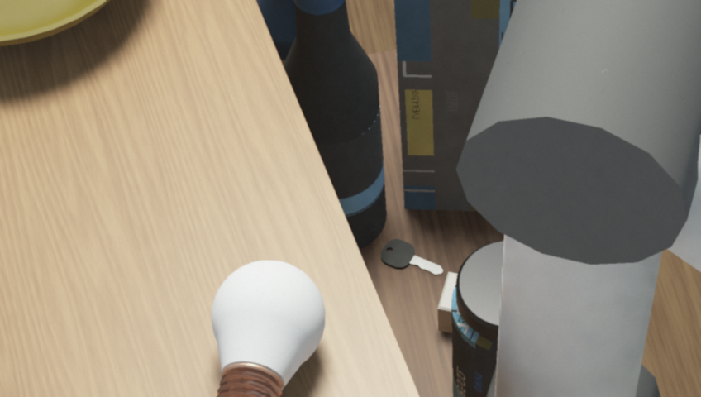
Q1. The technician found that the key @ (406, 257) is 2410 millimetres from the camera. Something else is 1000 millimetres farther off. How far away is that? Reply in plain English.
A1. It works out to 3410 millimetres.

